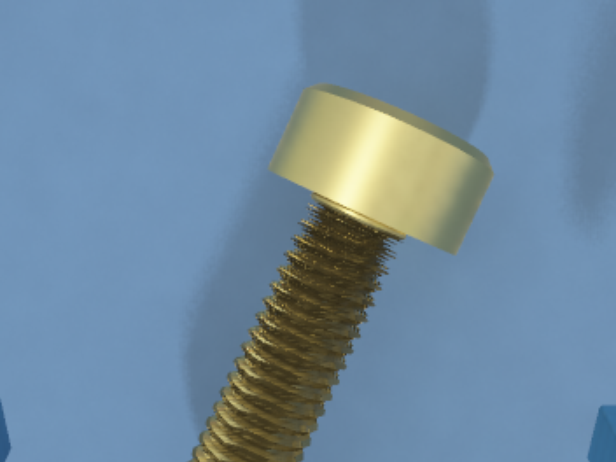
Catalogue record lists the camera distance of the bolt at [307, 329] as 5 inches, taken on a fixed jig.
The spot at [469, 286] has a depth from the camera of 5.6 inches.
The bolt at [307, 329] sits 5 inches from the camera.
